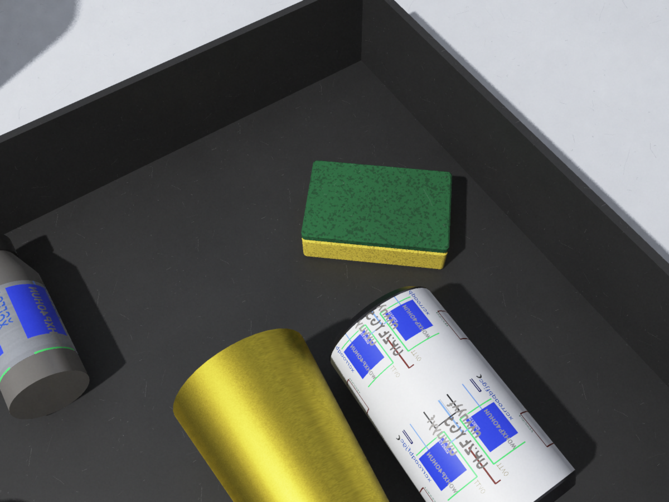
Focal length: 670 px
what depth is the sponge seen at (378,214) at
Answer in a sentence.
The sponge seen at (378,214) sits 40.6 centimeters from the camera.
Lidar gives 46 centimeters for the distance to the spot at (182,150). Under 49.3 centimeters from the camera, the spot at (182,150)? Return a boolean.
true
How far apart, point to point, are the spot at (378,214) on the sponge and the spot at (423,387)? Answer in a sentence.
The 3D distance between the spot at (378,214) on the sponge and the spot at (423,387) comes to 12.6 centimeters.
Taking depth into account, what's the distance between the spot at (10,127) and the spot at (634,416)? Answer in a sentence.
The straight-line distance between the spot at (10,127) and the spot at (634,416) is 44.7 centimeters.
